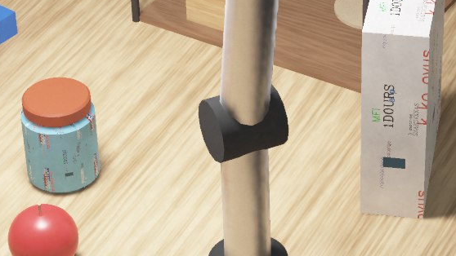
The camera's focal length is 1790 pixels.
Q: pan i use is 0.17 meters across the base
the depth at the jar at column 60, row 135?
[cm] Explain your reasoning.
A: Actual size ~ 11.0 cm
Endpoints: (53, 77), (67, 192)
Size in pixels = sqrt((67 - 53)**2 + (192 - 77)**2) = 116 px
Depth = focal length * actual size / size in pixels = 1790 * 11.0 / 116 = 169.7 cm
